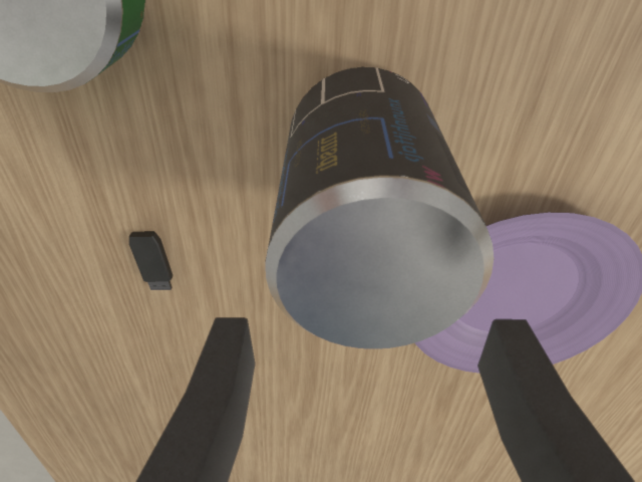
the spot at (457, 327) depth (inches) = 12
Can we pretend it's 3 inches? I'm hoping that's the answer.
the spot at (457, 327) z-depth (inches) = 12
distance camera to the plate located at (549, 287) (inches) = 11
